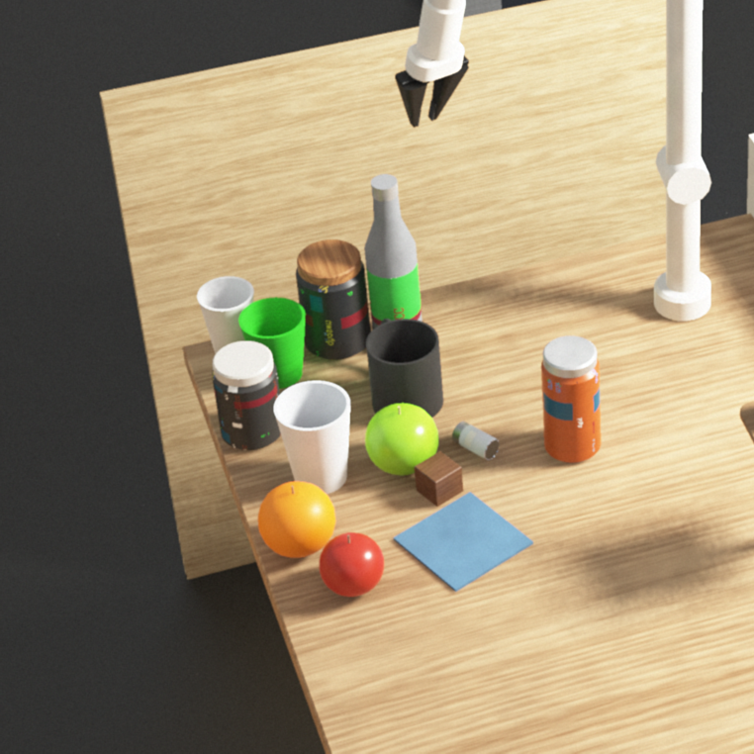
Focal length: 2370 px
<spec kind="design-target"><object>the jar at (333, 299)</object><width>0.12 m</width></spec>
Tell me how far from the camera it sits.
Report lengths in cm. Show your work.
Physical span ~ 7.9 cm
Edges: (300, 303), (367, 295)
Span in the image = sqrt((367 - 300)**2 + (303 - 295)**2) = 67 px
Depth = focal length * physical span / span in the image = 2370 * 7.9 / 67 = 279.4 cm
